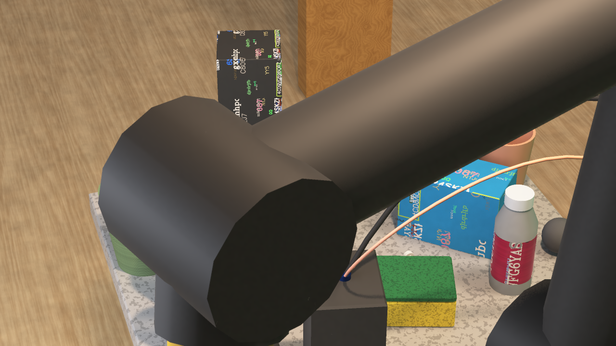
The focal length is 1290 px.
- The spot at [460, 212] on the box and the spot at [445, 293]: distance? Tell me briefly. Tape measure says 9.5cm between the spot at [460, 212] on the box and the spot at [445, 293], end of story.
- Straight line: 9.5cm.
